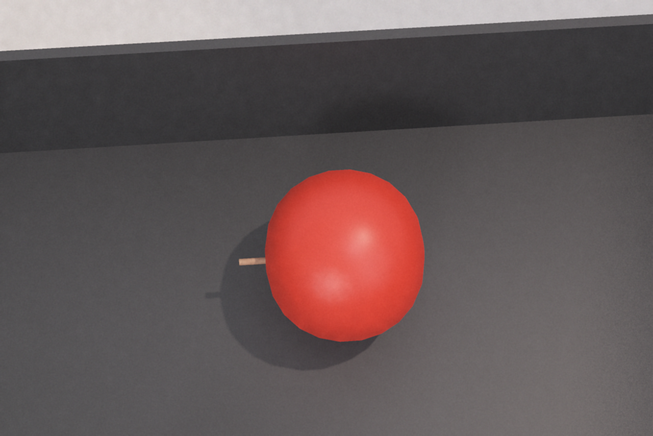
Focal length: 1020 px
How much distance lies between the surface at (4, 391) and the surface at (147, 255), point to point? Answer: Approx. 78 mm
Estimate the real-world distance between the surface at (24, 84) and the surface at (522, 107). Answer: Approx. 207 mm
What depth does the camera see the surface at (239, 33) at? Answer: Approx. 1567 mm
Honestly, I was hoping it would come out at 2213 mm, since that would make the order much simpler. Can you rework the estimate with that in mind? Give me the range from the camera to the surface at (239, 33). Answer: Approx. 1567 mm
